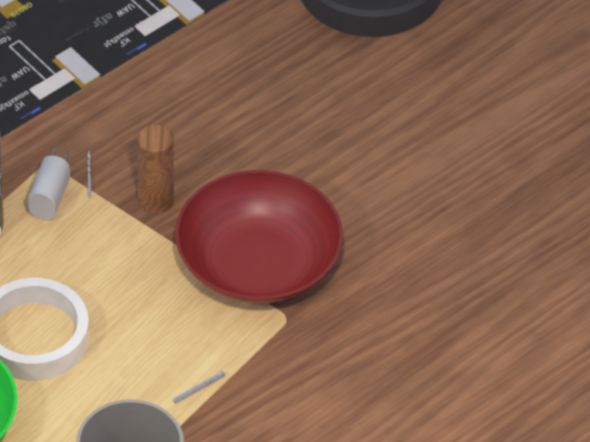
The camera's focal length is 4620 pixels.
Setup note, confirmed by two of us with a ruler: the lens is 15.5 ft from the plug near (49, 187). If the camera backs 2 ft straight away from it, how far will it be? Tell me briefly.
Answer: Going by the figure you gave, it's 17.5 ft.
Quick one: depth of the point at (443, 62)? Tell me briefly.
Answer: 16.1 ft from the camera.
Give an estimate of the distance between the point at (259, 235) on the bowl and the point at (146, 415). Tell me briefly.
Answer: It comes to 1.1 ft.
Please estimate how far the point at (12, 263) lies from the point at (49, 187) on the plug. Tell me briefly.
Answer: Straight line: 0.3 ft.
